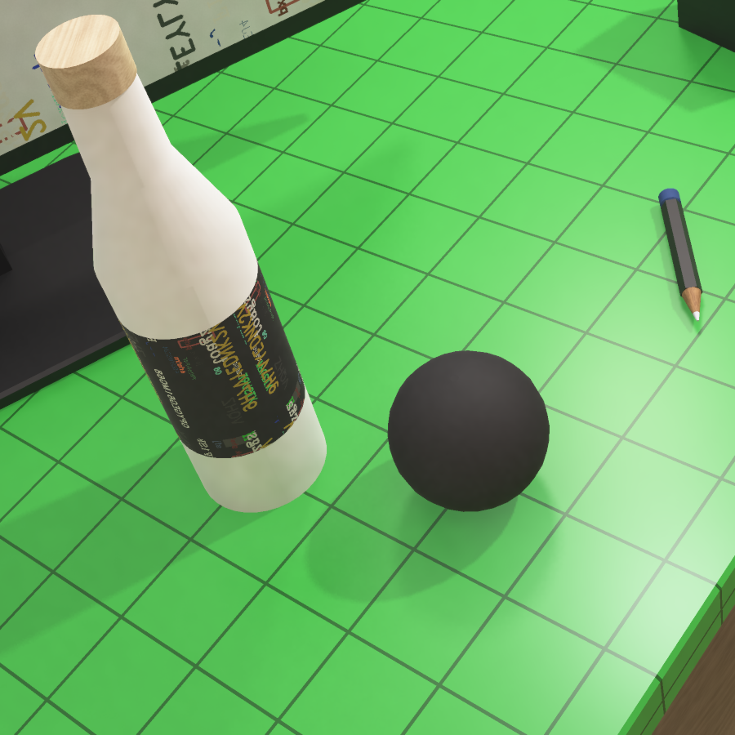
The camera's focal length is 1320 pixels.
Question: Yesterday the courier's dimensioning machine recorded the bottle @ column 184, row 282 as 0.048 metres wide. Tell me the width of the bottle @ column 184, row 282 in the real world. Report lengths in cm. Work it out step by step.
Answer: Actual size = 4.8 cm (as stated)
No estimate is needed, so the answer is 4.8 cm.
